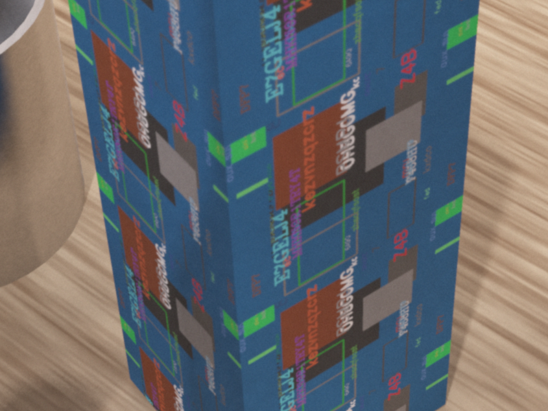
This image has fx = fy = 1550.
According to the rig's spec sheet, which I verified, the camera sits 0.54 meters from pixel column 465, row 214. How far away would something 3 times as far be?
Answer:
1.62 meters.
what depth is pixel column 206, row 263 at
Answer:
0.385 meters.
